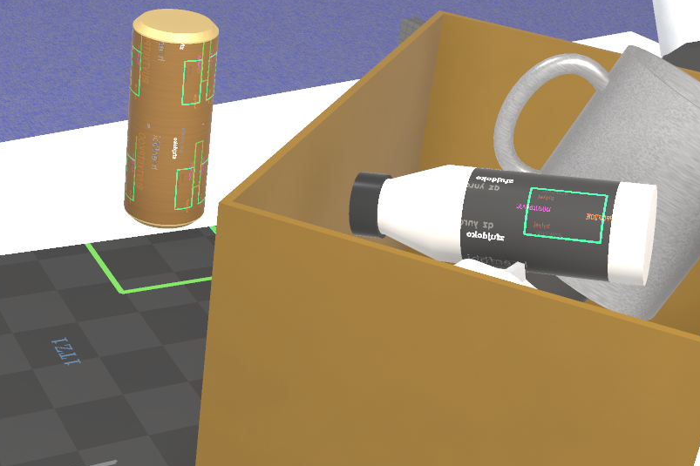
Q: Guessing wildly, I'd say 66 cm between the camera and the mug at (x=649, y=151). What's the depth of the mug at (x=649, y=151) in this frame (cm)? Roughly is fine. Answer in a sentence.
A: Relative to the camera, the mug at (x=649, y=151) sits at a depth of 60 cm.
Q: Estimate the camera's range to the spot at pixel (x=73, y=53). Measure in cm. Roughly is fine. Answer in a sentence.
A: The spot at pixel (x=73, y=53) is at a depth of 295 cm.
